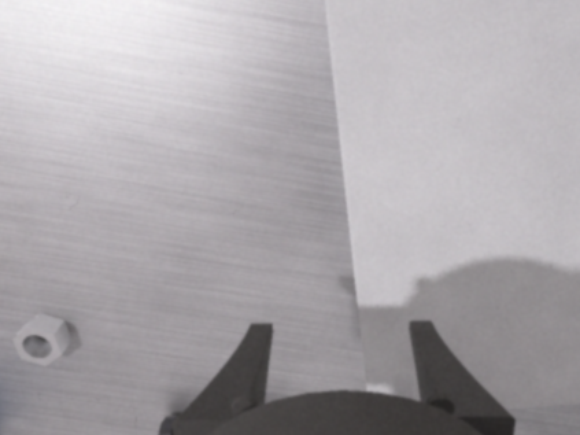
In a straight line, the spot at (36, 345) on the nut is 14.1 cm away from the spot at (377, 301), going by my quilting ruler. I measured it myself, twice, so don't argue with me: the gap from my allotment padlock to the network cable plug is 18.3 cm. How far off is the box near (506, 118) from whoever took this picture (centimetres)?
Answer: 13.4
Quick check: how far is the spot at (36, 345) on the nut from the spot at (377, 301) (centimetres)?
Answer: 14.1
